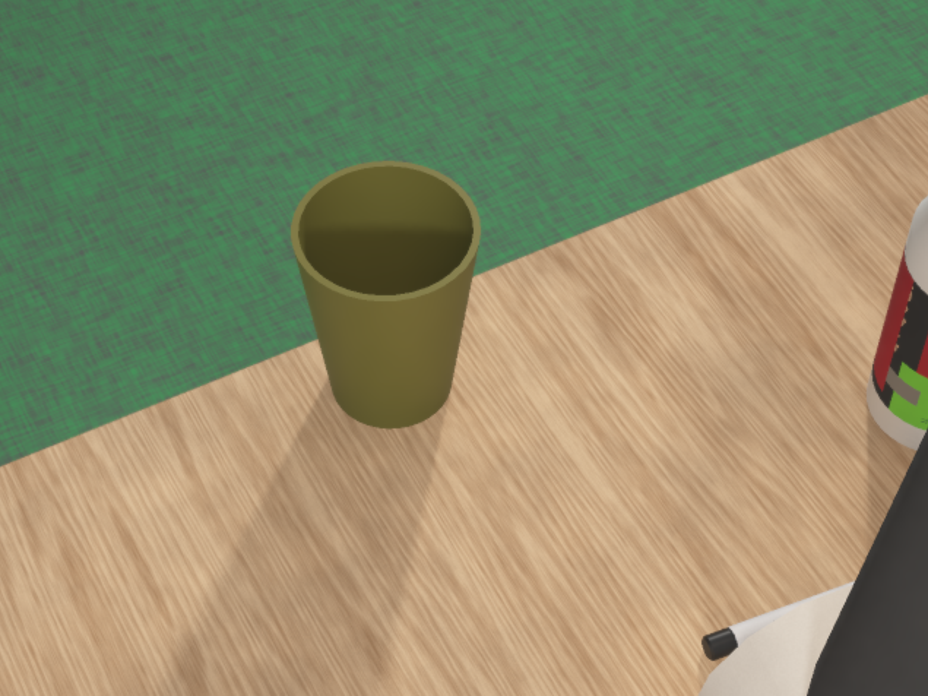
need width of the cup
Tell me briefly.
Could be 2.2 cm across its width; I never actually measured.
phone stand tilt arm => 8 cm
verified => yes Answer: I'd say 6.9 cm.
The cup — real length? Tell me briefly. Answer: Maybe 11.3 cm.
